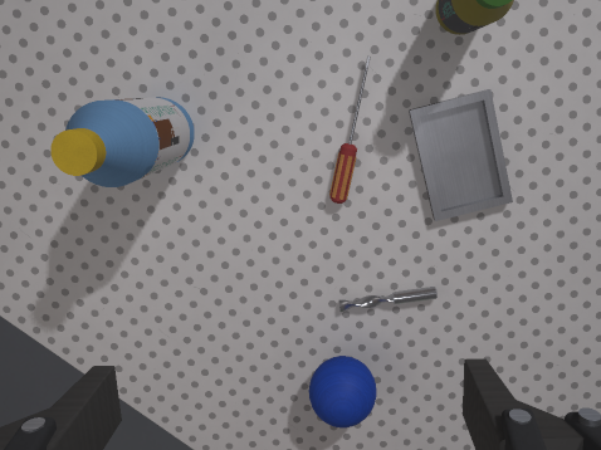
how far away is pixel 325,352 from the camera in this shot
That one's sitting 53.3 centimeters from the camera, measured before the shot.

That's given as 53.3 centimeters.

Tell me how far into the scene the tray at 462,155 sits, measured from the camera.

46.8 centimeters.

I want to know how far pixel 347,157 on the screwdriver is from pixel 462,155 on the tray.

It comes to 10.6 centimeters.

